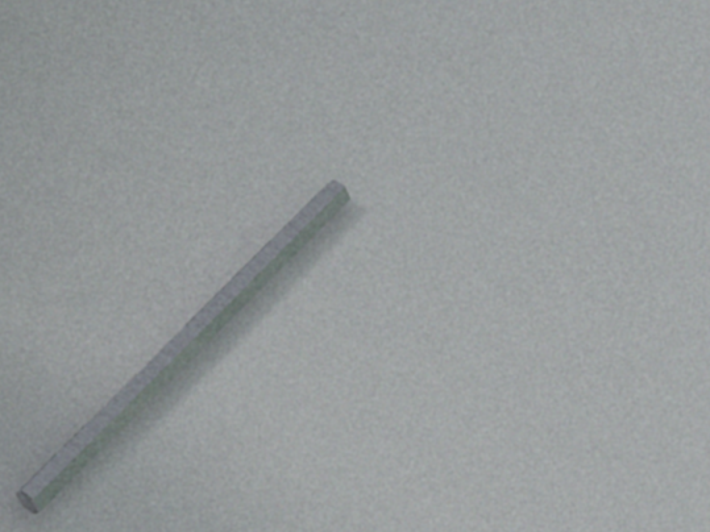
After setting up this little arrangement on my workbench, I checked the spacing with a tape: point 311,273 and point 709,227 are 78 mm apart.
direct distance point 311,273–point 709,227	78 mm
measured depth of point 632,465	411 mm
